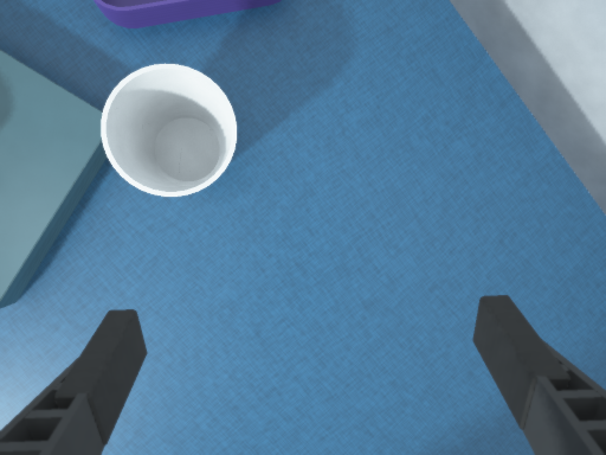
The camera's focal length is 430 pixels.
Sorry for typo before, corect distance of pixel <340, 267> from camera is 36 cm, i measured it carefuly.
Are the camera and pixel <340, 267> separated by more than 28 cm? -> Yep.
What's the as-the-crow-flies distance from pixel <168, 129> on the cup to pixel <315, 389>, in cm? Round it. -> 24 cm.
